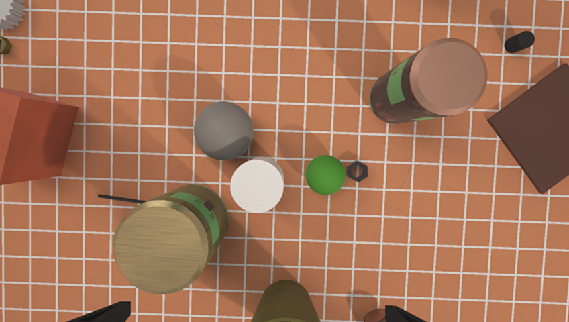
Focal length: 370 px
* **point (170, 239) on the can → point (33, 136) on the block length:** 16.6cm.
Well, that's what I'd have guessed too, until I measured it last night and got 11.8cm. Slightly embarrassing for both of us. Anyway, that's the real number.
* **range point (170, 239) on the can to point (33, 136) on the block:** 11.8cm.
